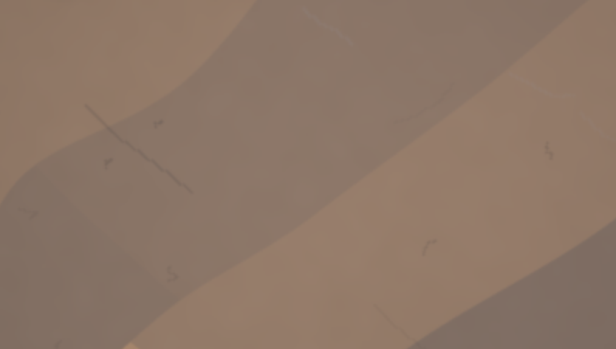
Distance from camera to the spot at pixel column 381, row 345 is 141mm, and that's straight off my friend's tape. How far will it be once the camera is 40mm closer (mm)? 101mm
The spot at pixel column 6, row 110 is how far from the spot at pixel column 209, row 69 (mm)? approximately 45mm
